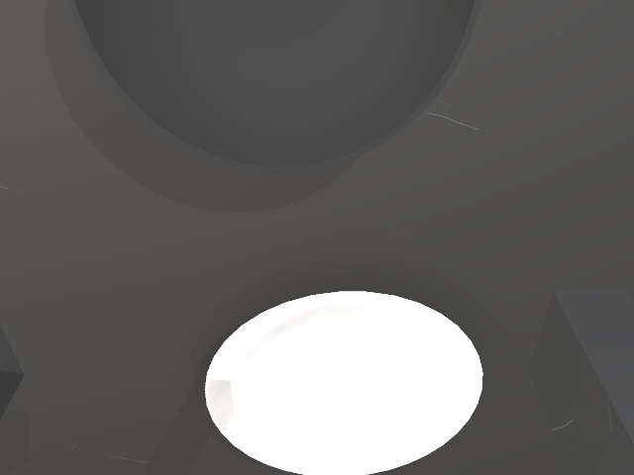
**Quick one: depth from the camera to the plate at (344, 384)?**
0.41 m

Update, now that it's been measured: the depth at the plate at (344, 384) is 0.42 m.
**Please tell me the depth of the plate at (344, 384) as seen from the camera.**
0.42 m

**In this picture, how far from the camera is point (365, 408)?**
0.44 m

